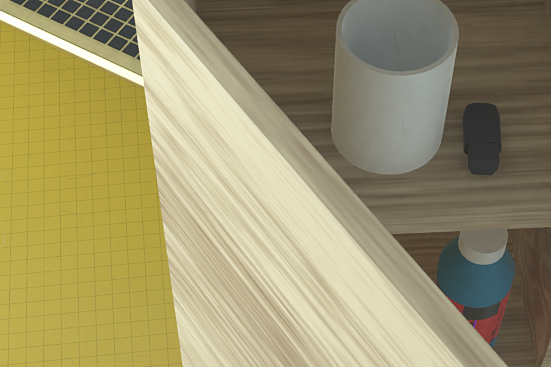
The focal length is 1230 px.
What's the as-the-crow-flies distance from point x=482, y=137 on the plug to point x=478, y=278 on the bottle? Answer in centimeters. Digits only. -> 12
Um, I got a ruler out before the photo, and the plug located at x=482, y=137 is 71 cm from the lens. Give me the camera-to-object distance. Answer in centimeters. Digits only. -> 71
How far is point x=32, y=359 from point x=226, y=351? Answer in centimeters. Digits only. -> 47
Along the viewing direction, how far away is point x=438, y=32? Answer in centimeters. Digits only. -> 69
